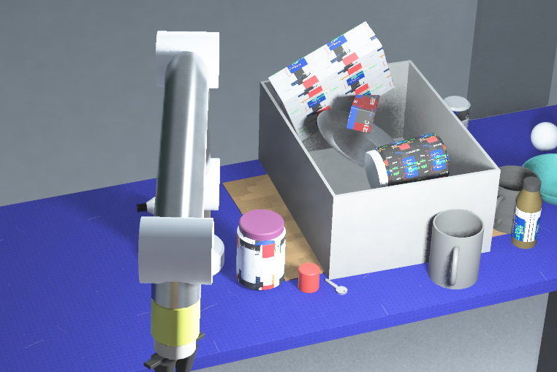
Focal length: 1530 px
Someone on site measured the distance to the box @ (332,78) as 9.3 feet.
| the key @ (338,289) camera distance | 8.9 feet. |
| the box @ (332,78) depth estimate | 9.3 feet. |
